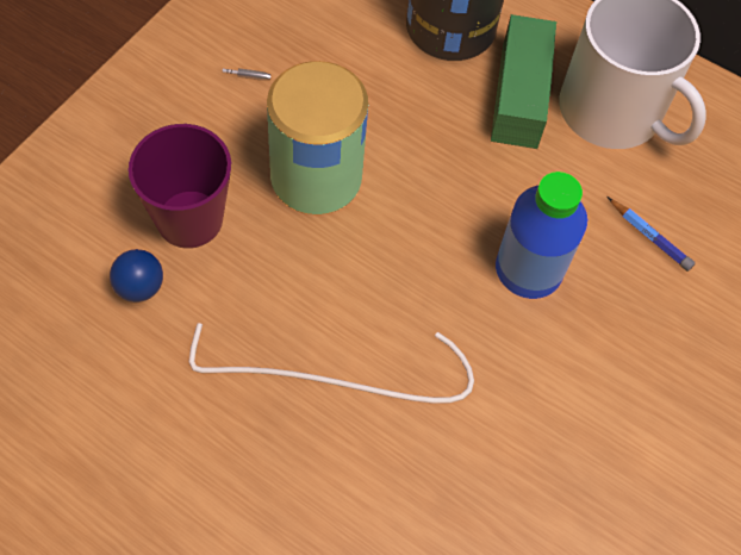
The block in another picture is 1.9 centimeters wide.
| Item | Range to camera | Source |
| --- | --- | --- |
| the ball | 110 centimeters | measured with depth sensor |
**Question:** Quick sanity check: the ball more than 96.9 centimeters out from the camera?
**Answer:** yes

